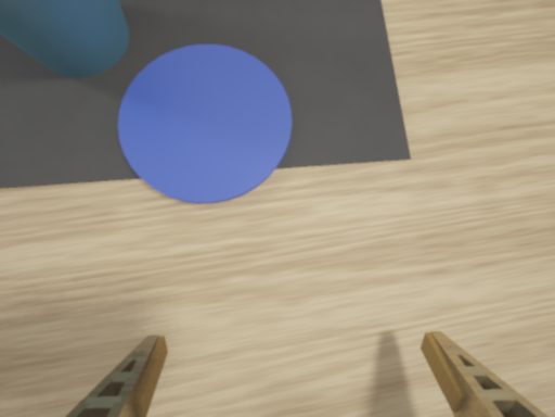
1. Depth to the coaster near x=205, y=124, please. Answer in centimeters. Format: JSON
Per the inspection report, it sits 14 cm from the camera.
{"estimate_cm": 14}
